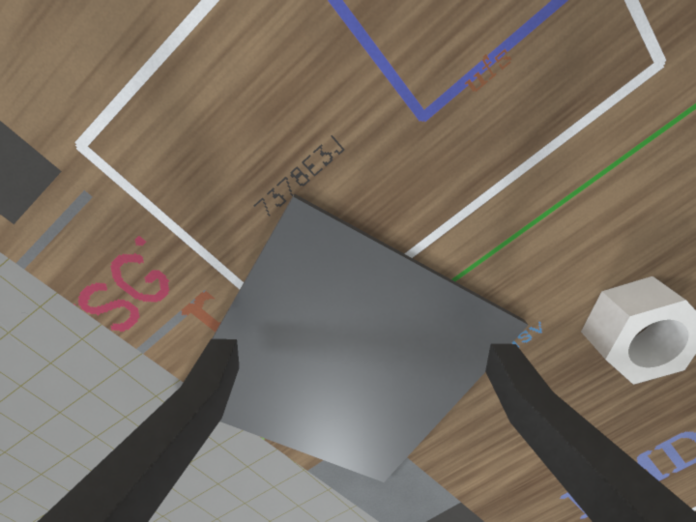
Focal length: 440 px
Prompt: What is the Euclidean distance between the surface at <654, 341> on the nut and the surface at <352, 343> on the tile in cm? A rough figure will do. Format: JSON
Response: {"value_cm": 12}

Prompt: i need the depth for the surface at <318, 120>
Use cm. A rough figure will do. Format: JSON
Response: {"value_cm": 13}

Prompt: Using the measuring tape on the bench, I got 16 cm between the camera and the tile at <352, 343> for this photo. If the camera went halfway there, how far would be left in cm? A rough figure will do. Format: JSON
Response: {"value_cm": 8}

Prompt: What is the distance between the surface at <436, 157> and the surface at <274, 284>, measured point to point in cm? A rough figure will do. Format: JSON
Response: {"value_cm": 7}

